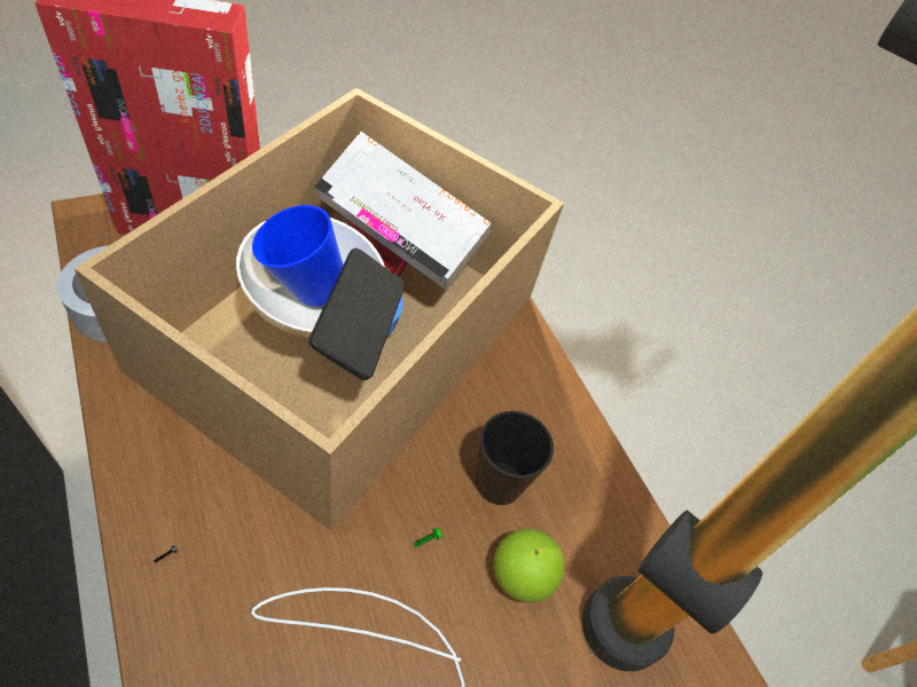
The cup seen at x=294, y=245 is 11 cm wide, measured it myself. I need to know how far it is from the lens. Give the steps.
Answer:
Actual size ≈ 11.0 cm (as stated)
Edges: (272, 216), (335, 279)
Size in pixels = √((335 - 272)² + (279 - 216)²) = 89 px
Focal length ≈ 680 px
Depth = focal length · actual size / size in pixels = 680 · 11.0 / 89 = 84.0 cm
